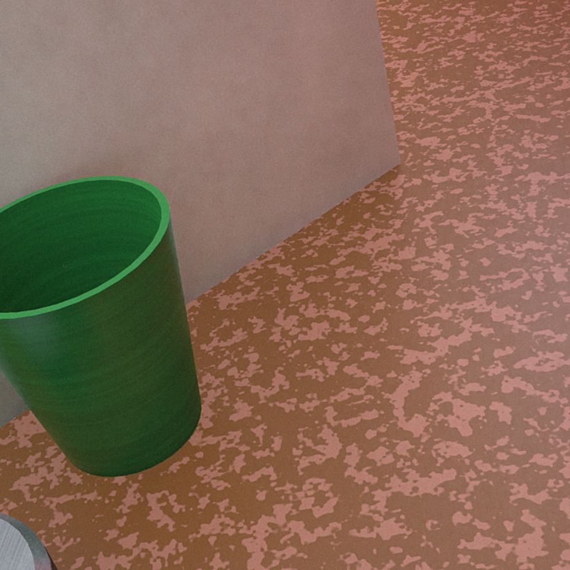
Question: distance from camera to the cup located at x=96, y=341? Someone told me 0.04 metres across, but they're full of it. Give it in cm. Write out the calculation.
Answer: Physical size: about 7.5 cm
Edges: (12, 387), (177, 261)
Size in pixels = sqrt((177 - 12)^2 + (387 - 261)^2) = 208 px
Focal length: about 940 px
Depth = focal length * physical size / size in pixels = 940 * 7.5 / 208 = 33.9 cm
